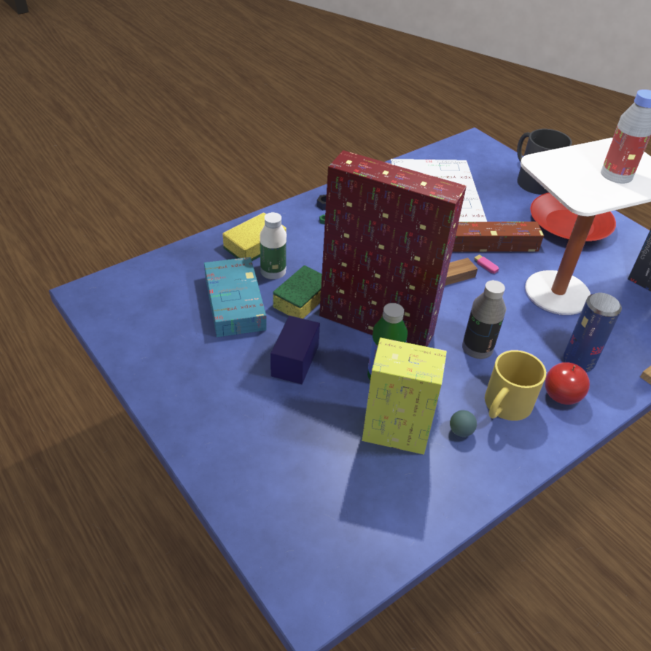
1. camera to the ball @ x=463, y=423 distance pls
roughly 40.9 inches
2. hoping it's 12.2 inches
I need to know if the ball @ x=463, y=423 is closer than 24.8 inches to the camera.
no
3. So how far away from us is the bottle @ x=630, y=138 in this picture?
roughly 41.5 inches
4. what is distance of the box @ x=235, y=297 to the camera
roughly 47.5 inches
